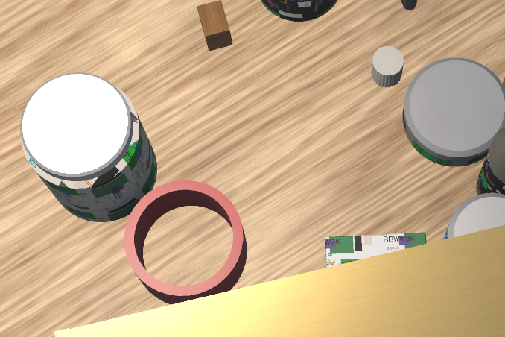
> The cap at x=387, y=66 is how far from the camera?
The camera sees the cap at x=387, y=66 at a depth of 105.2 cm.
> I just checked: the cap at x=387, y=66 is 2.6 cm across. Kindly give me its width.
The span of the cap at x=387, y=66 from edge to edge is 2.6 cm.
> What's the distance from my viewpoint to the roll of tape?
The z-distance from the camera to the roll of tape is 104.4 cm.
